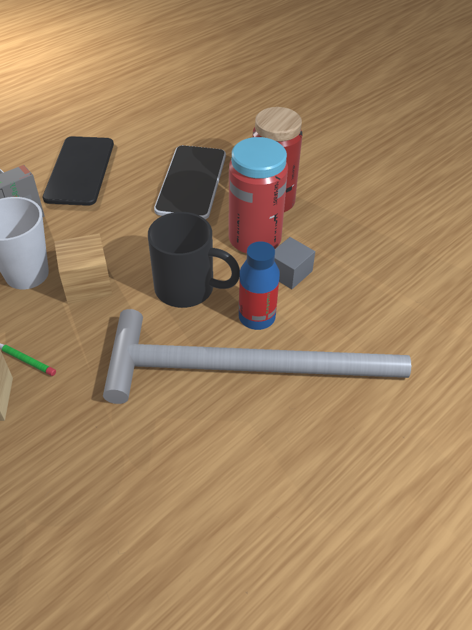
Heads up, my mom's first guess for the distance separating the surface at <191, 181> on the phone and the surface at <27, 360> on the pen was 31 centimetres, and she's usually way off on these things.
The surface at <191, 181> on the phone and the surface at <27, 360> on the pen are 36 centimetres apart.
